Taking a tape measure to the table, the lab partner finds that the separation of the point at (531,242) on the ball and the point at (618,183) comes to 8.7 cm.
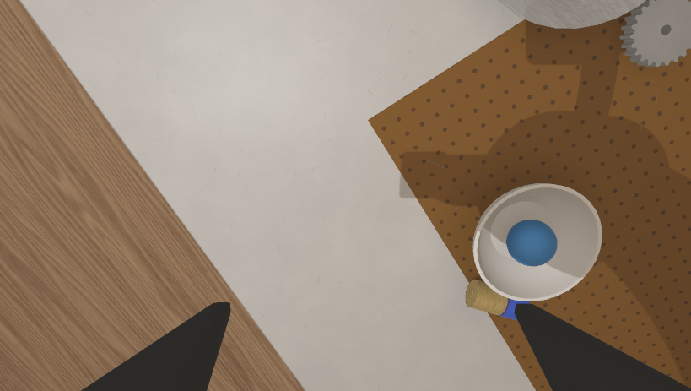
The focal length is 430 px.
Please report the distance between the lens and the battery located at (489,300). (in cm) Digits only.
31.6
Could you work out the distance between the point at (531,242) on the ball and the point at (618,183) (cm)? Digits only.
8.7
